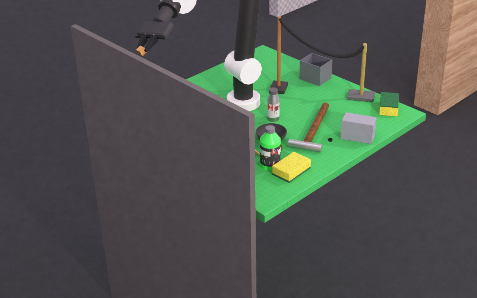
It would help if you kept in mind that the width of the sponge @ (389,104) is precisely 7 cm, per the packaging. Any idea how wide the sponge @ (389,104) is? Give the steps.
Physical span ~ 7.0 cm (from the question)
No estimate is needed, so the answer is 7.0 cm.
